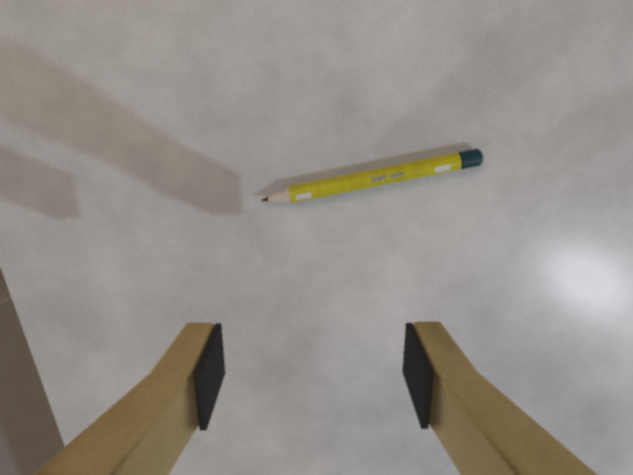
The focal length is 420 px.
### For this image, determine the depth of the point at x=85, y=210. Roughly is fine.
18 centimetres

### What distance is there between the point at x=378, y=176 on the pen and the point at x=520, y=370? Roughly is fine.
13 centimetres

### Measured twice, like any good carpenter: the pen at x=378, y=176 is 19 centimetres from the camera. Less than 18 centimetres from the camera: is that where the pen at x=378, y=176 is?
no

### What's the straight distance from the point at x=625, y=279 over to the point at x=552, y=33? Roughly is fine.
13 centimetres

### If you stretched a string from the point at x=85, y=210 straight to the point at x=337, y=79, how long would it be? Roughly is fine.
13 centimetres

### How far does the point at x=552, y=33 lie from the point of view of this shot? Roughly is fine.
18 centimetres

